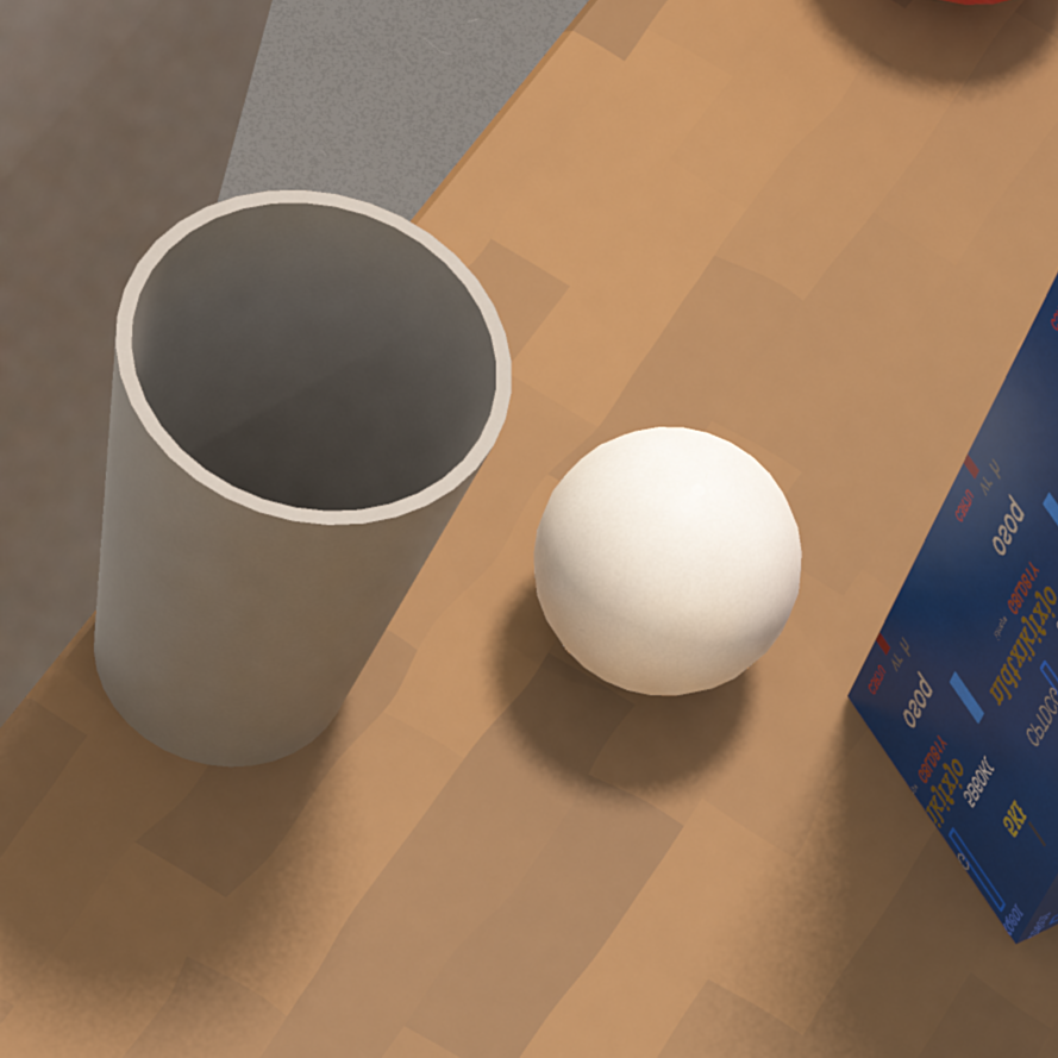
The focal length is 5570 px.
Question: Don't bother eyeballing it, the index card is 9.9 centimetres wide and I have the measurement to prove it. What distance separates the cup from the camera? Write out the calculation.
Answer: Real size: about 7.3 cm
Edge pixels: (107, 467), (465, 492)
Size in pixels = sqrt((465 - 107)^2 + (492 - 467)^2) = 359 px
Depth = focal length * real size / size in pixels = 5570 * 7.3 / 359 = 113.3 cm
